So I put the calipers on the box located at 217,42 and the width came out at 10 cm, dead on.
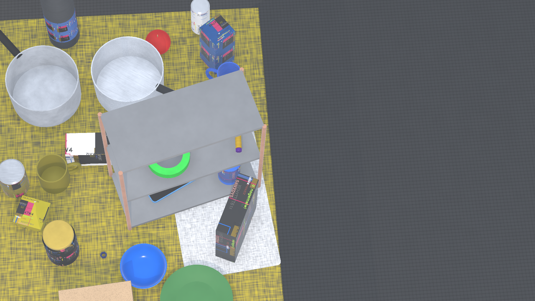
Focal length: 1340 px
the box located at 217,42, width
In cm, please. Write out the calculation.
True span = 10.0 cm (from the question)
So the width is 10.0 cm.
